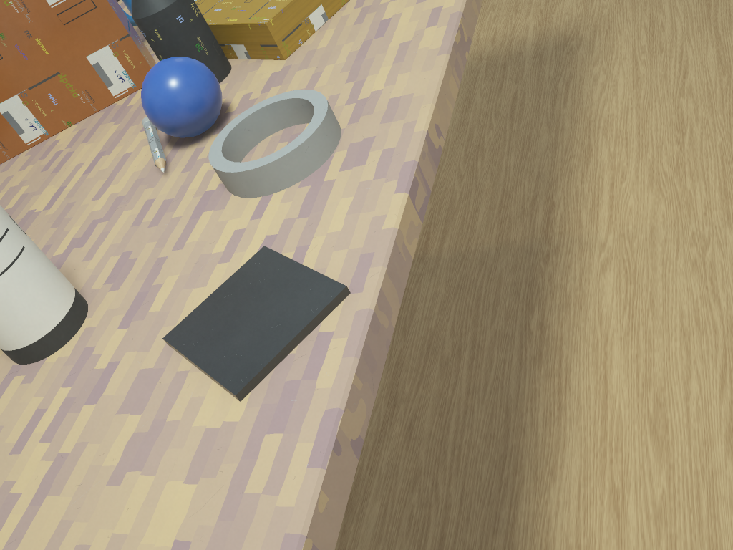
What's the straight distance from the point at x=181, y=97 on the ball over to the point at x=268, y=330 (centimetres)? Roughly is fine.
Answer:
Approximately 27 centimetres
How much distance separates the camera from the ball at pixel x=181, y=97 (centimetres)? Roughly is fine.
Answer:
Approximately 63 centimetres
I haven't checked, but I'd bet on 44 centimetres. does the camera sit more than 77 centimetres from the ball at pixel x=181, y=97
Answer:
No
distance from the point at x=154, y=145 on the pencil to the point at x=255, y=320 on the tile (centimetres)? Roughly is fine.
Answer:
Approximately 29 centimetres
